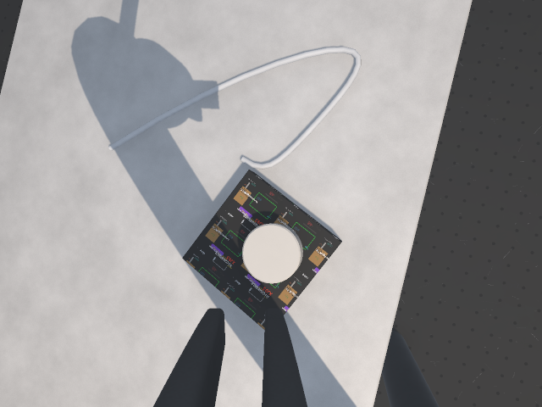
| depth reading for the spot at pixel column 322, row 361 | 15.8 in |
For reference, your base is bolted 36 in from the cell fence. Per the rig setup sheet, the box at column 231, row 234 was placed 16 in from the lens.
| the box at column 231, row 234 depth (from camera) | 16 in |
